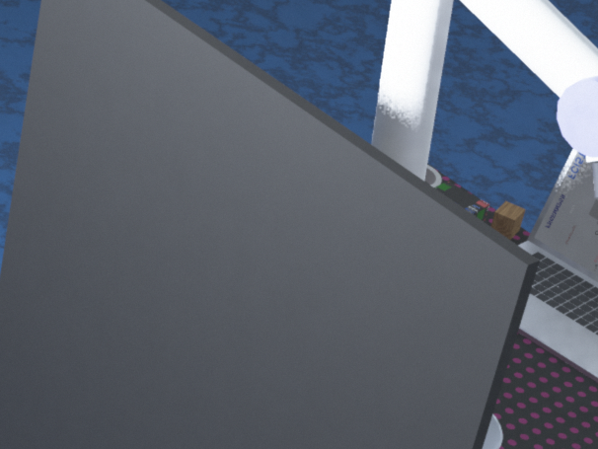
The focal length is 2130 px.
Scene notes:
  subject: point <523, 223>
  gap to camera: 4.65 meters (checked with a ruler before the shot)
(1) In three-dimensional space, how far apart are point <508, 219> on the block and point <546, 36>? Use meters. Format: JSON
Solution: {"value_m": 0.61}
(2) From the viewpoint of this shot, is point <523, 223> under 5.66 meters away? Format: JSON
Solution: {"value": true}
